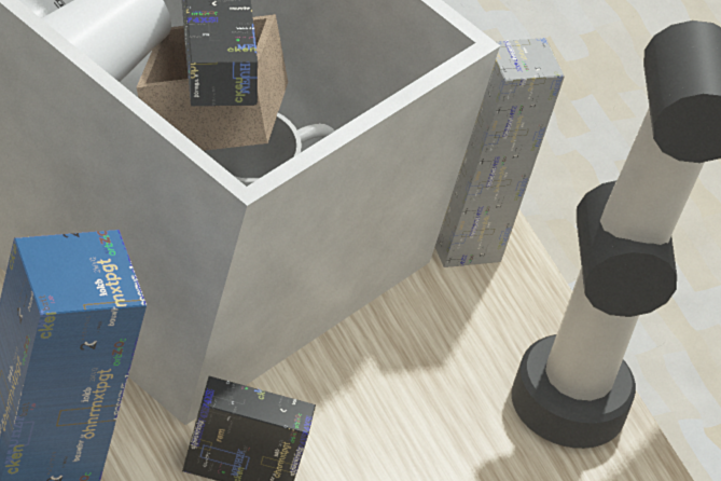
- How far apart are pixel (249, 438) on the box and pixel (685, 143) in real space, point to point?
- 1.2 ft
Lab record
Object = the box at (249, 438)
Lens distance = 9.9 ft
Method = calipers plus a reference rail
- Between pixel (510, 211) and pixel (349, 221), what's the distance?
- 0.6 ft
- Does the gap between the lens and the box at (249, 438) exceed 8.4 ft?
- yes
